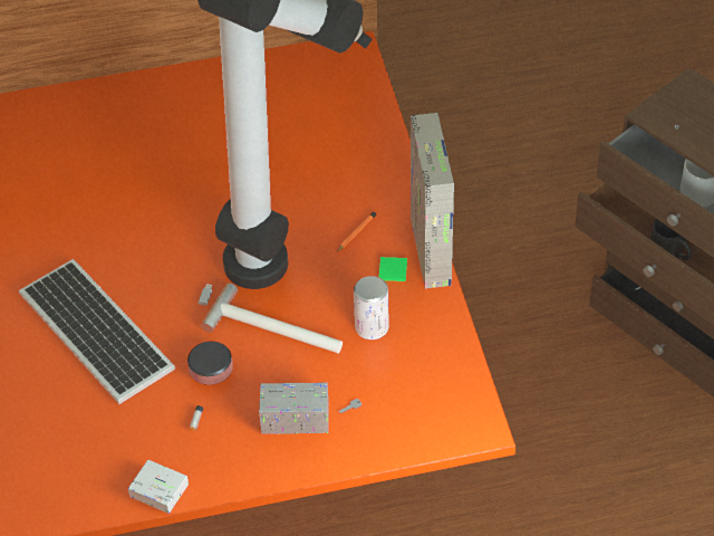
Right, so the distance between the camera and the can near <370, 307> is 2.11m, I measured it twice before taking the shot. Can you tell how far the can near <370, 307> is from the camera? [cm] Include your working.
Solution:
Distance from the camera: about 211.0 cm, as given
So the depth is 211.0 cm.
